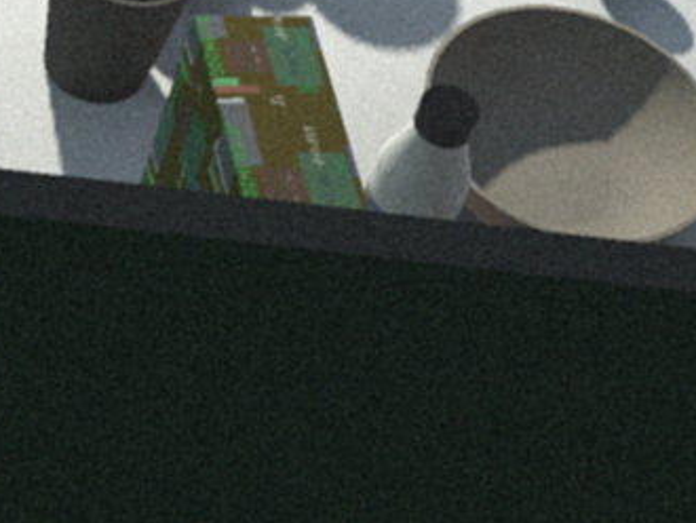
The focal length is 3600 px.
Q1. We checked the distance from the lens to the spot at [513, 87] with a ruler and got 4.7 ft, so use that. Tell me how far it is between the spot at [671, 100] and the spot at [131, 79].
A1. approx. 0.7 ft

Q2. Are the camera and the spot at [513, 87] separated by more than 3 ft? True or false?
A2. true

